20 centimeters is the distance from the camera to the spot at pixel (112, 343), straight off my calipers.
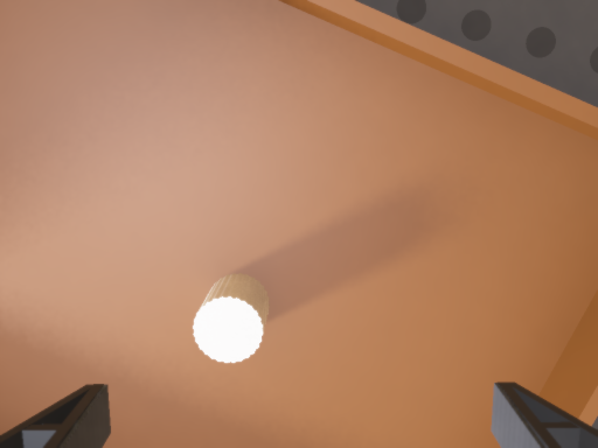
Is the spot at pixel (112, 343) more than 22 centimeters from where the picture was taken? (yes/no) no
